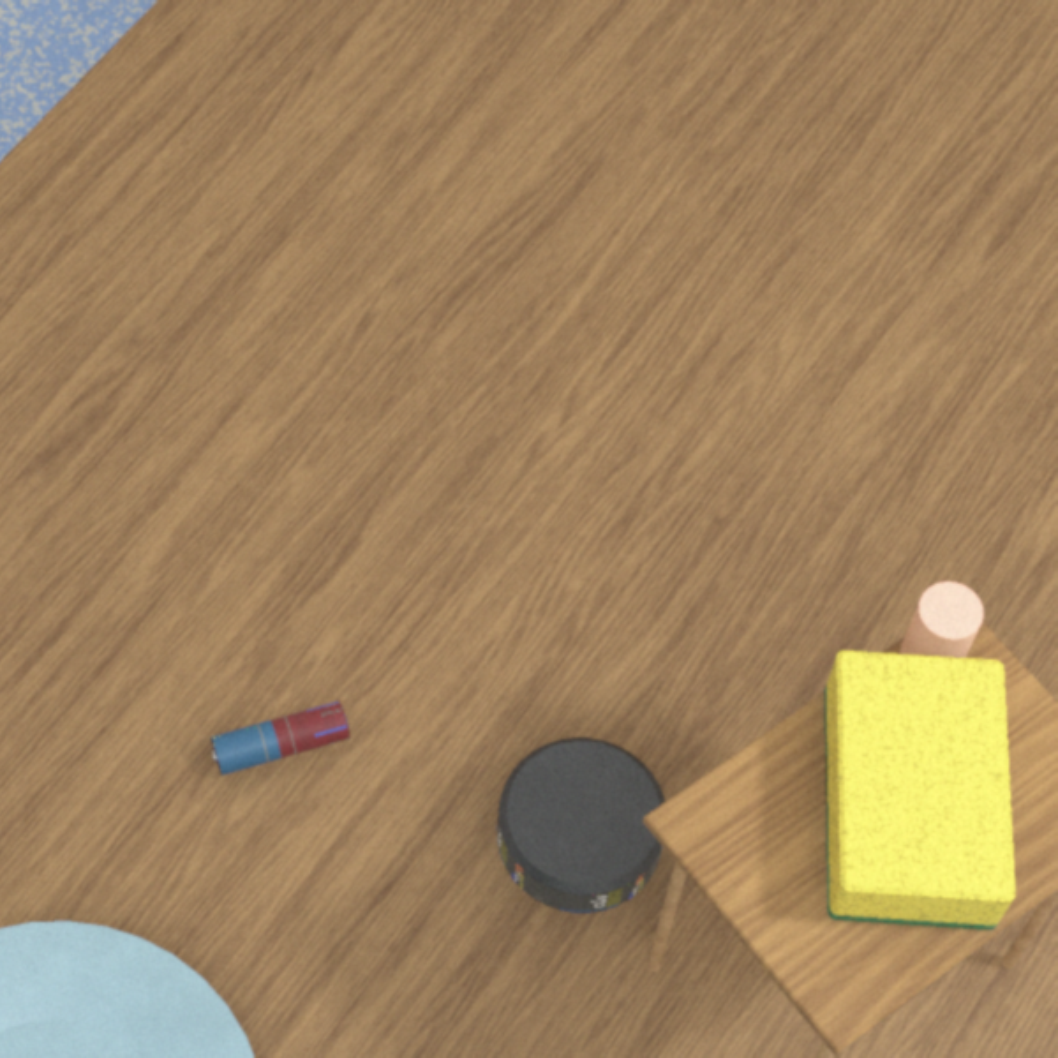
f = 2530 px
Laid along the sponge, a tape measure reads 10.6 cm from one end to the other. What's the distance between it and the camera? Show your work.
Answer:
Actual size = 10.6 cm, as given
Endpoints: (917, 655), (921, 925)
Size in the image = √((921 − 917)² + (925 − 655)²) = 270 px
Distance = focal length × actual size ÷ size in the image = 2530 × 10.6 ÷ 270 = 99.3 cm
